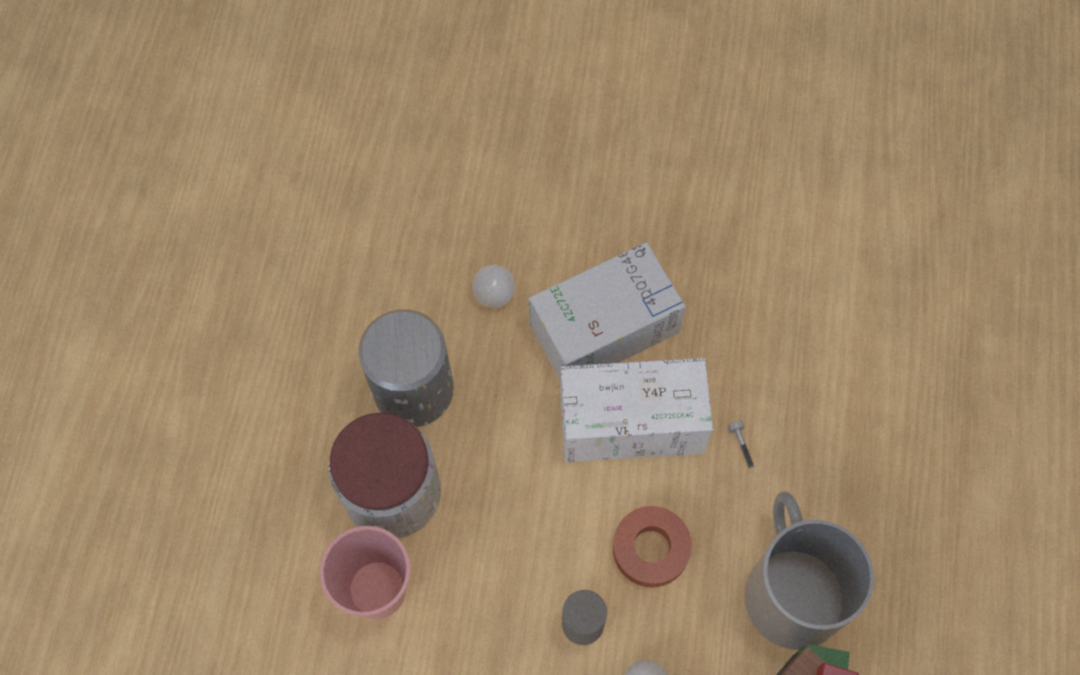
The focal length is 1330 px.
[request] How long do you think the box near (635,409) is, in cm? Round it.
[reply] 13 cm
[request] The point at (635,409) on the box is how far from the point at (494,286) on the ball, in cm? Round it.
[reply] 18 cm
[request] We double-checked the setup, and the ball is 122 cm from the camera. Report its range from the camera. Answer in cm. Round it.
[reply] 122 cm
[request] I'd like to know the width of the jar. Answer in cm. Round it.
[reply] 8 cm
